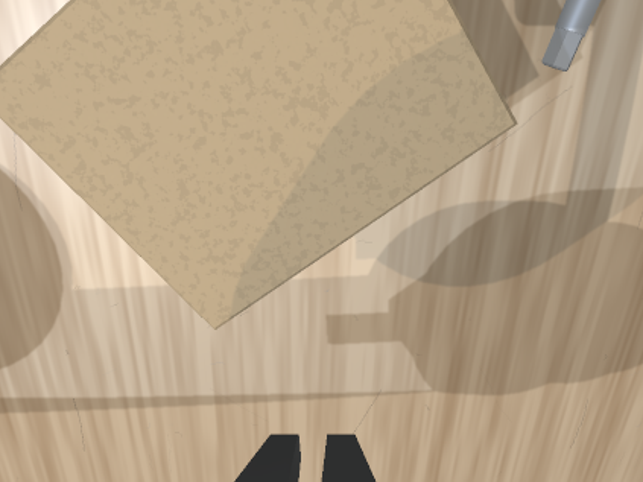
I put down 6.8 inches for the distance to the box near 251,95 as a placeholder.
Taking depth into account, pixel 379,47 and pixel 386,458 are 7.4 inches apart.
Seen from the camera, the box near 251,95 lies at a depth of 3.9 inches.
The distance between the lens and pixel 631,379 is 8.4 inches.
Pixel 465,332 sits 8 inches from the camera.
